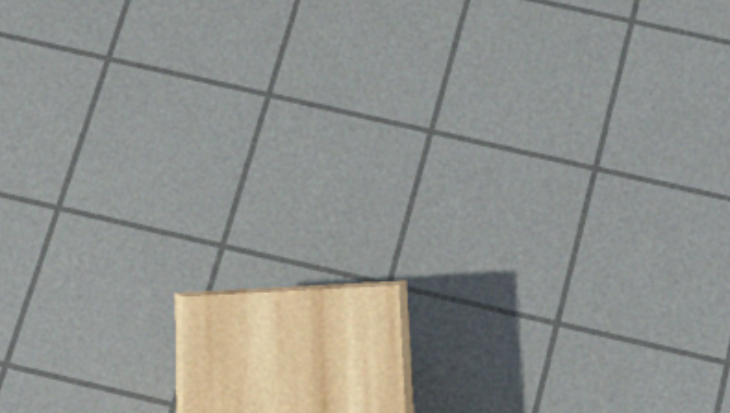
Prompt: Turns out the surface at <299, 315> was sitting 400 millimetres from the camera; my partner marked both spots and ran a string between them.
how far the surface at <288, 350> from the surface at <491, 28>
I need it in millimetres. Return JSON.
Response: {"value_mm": 92}

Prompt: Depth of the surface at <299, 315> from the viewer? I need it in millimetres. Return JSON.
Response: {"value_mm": 400}

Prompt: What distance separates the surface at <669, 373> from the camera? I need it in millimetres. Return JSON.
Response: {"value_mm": 432}

